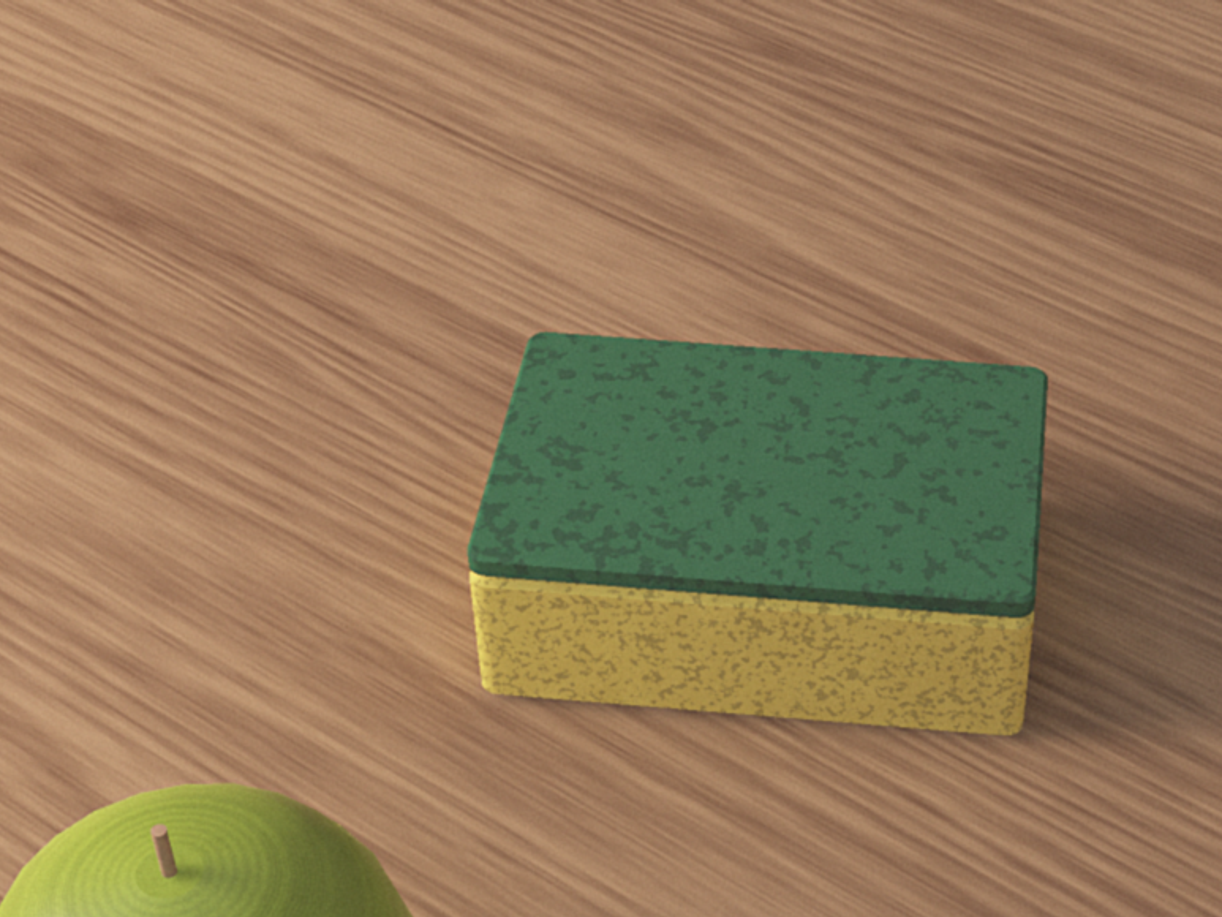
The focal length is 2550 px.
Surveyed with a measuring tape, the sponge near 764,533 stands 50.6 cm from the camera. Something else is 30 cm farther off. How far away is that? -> It works out to 80.6 cm.
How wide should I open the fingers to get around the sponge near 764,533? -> 11.2 cm wide.
